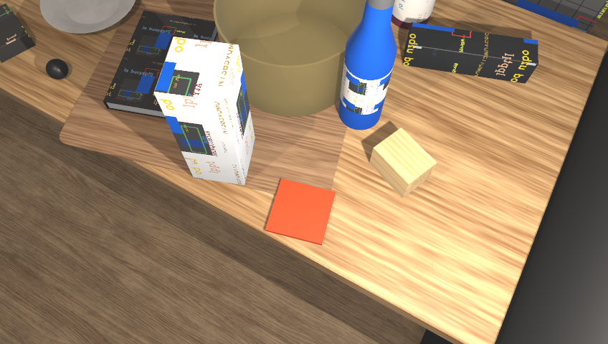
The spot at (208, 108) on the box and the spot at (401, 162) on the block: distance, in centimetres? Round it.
Looks like 26 centimeters.
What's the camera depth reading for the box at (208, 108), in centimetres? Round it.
Approximately 49 centimeters.
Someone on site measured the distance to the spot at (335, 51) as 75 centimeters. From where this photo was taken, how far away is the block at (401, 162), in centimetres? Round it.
62 centimeters from the camera.
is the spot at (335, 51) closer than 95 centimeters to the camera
Yes.
